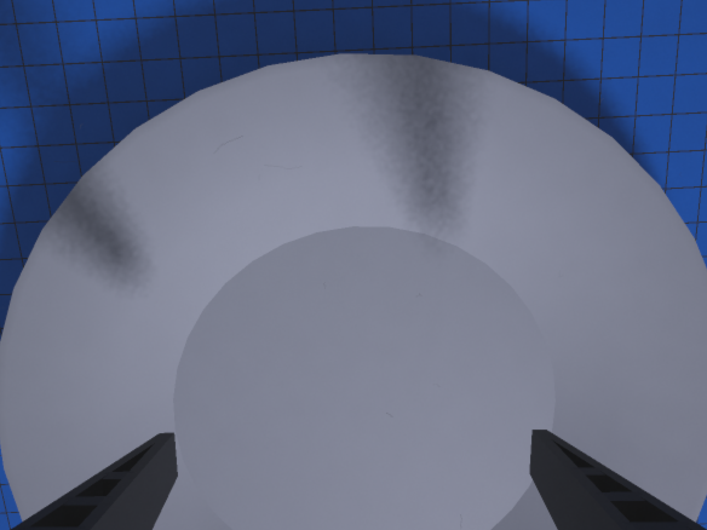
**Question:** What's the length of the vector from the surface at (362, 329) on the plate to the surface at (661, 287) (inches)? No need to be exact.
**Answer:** 4 in

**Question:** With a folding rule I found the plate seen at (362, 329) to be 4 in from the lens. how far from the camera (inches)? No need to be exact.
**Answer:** 4 in

